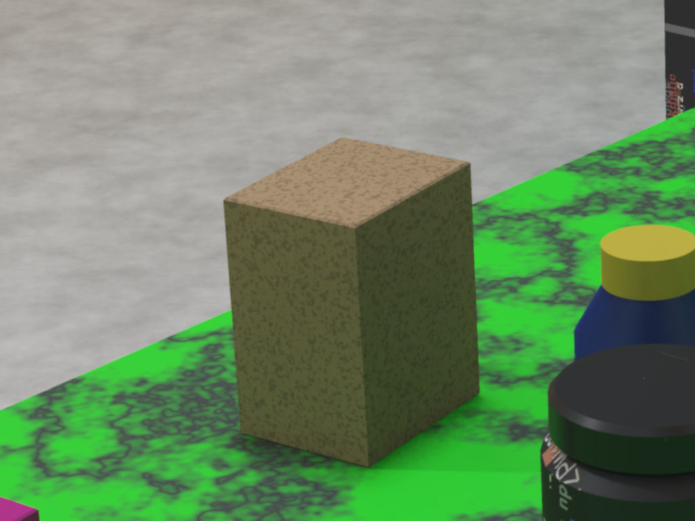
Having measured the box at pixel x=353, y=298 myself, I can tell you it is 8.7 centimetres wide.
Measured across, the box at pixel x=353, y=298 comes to 8.7 centimetres.
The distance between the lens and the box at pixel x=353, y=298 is 98.8 centimetres.
